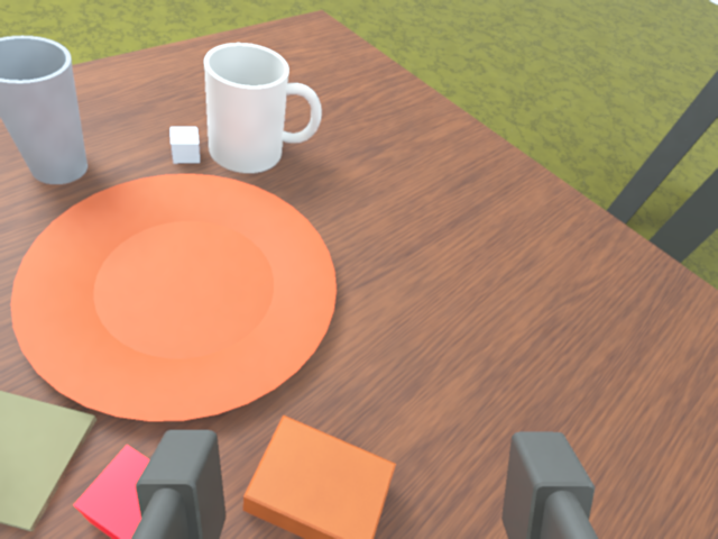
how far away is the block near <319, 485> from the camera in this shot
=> About 30.5cm.
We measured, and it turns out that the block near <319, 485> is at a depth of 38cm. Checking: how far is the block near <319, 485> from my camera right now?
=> According to the information above, 38cm.
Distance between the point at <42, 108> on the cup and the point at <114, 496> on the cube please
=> 37.6cm
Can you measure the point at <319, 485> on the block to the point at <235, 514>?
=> It comes to 7.6cm.
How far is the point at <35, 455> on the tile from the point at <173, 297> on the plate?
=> I get 17.6cm.
